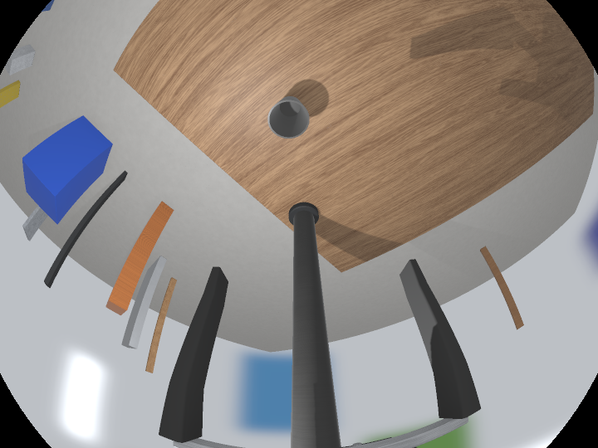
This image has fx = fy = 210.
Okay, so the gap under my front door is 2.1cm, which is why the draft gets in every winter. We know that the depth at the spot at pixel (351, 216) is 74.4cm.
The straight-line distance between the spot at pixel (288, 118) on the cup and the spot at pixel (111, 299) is 153.5cm.
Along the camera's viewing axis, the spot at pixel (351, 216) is 74.4cm out.
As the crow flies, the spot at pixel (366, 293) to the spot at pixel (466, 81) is 306.5cm.
